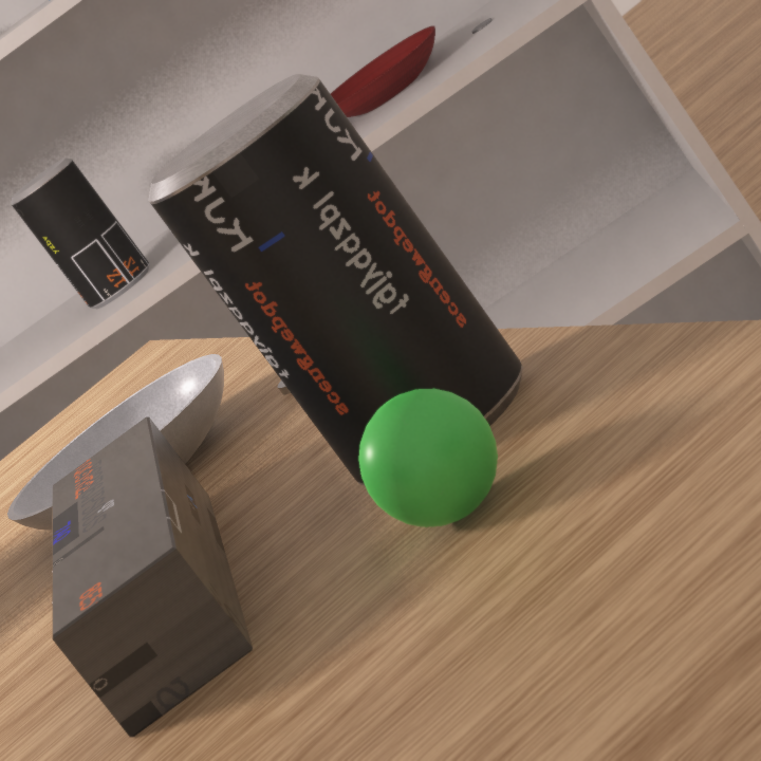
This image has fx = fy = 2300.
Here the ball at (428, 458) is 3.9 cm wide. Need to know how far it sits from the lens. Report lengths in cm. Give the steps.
Physical size = 3.9 cm (given)
Opposite edges: (379, 409), (477, 506)
Size in pixels = sqrt((477 - 379)**2 + (506 - 409)**2) = 138 px
Depth = focal length * physical size / size in pixels = 2300 * 3.9 / 138 = 65.0 cm
